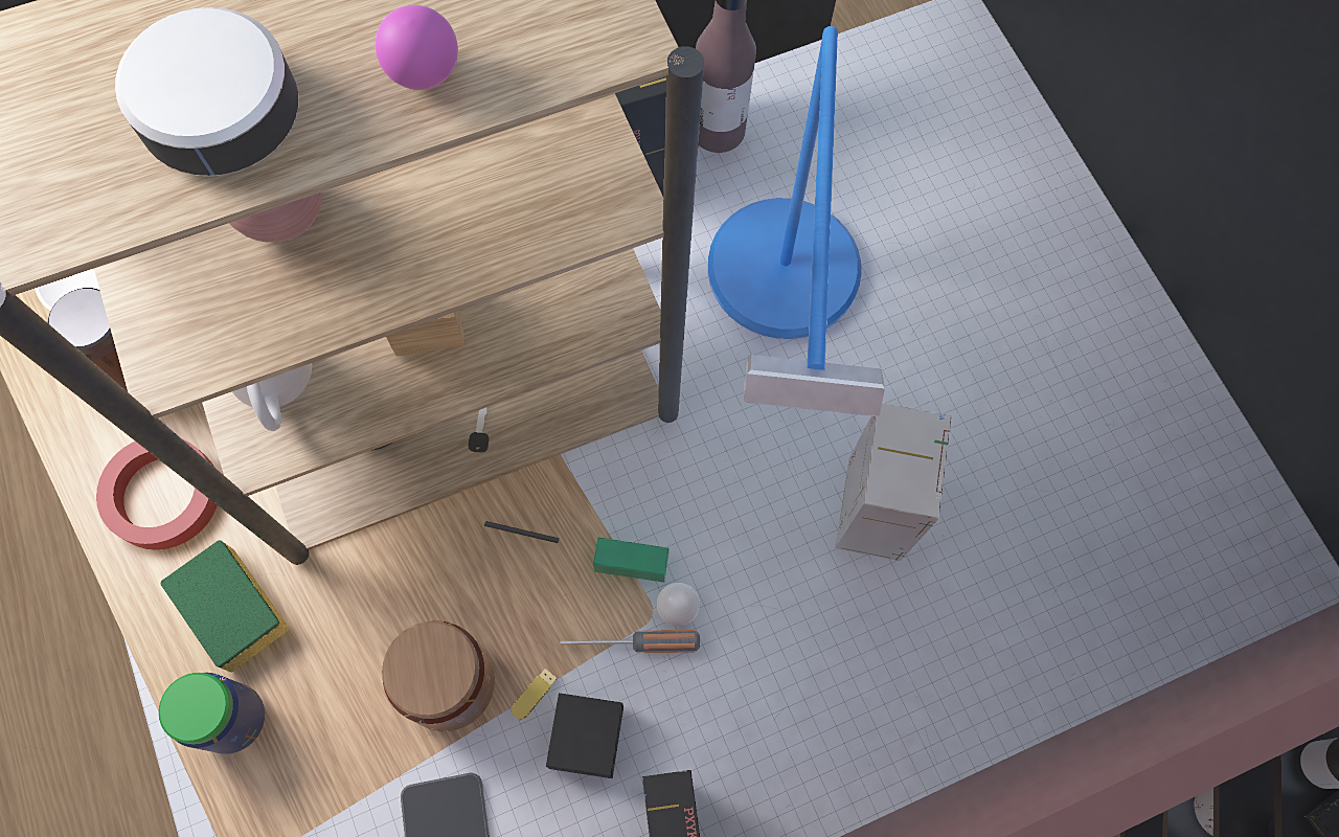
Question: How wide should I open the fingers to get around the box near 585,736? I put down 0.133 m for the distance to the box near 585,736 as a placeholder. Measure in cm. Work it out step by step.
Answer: Distance ≈ 102.6 cm
Endpoints: (552, 730), (617, 740)
Size in pixels = sqrt((617 - 552)^2 + (740 - 730)^2) = 66 px
Focal length ≈ 1170 px
Physical size = distance * size in pixels / focal length = 102.6 * 66 / 1170 = 5.8 cm
